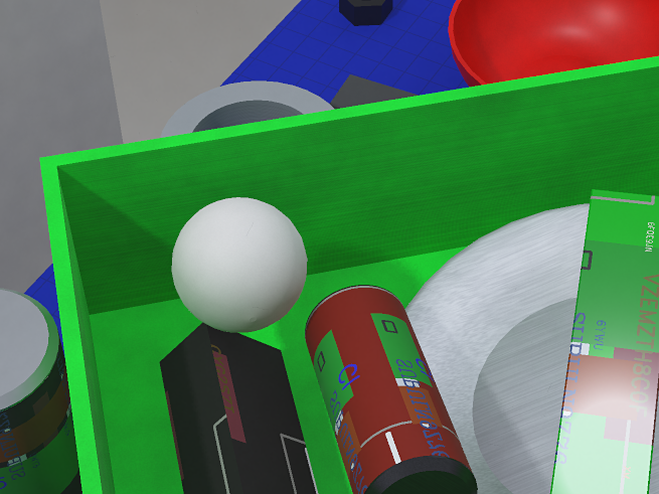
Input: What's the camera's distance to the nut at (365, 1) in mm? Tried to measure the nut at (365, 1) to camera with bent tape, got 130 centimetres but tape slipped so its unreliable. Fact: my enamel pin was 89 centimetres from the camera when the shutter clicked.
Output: Approx. 947 mm.
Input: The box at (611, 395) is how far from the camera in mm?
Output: Approx. 638 mm.
